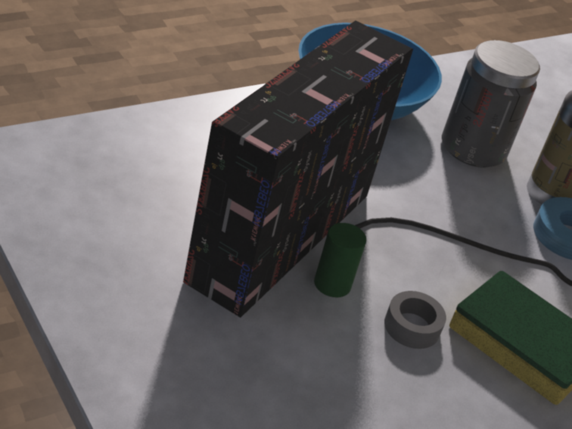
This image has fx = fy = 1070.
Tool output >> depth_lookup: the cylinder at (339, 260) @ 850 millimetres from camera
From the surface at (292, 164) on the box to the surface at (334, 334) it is 157 millimetres.
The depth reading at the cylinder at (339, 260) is 850 millimetres.
